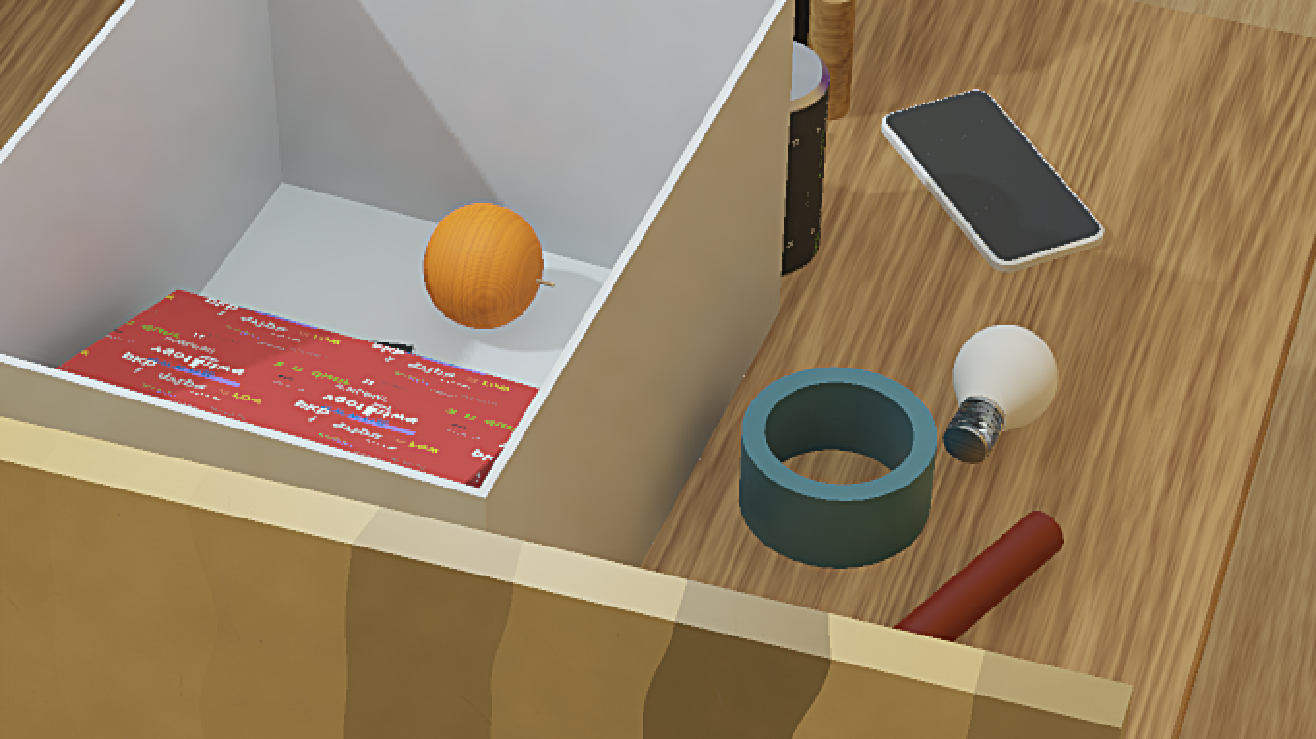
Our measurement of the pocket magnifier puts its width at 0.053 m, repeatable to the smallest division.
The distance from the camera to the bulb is 1.8 m.
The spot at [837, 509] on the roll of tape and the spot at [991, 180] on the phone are 0.32 m apart.
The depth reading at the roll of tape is 1.74 m.
